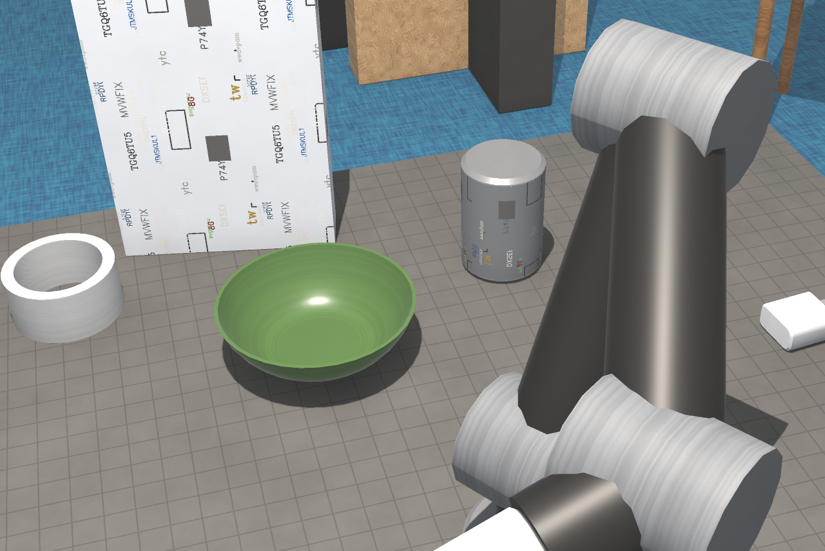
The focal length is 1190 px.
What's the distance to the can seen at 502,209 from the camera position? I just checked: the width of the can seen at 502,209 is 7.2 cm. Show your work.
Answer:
Physical size = 7.2 cm (from the question)
Edges: (461, 210), (543, 210)
Apparent size = 543 - 461 = 82 px
Distance from the camera = focal length * physical size / apparent size = 1190 * 7.2 / 82 = 104.5 cm
